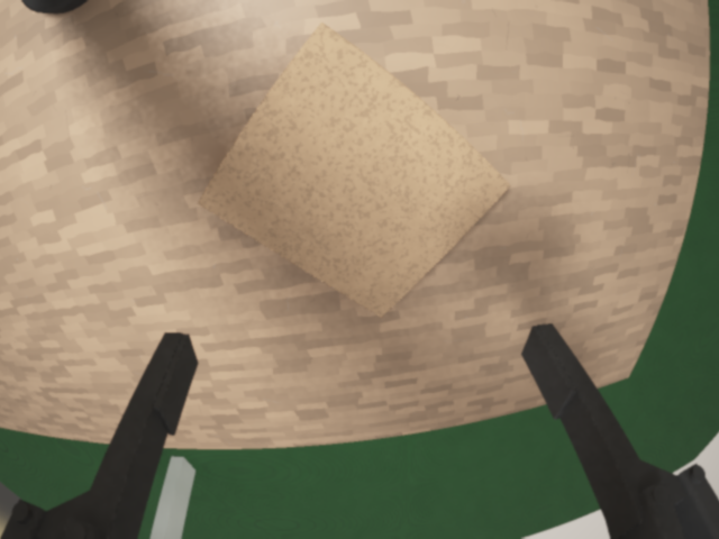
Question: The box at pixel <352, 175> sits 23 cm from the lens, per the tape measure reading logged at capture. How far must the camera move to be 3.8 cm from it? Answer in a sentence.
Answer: It works out to 19.2 cm.

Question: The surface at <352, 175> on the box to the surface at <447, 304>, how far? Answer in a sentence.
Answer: It comes to 15.9 cm.

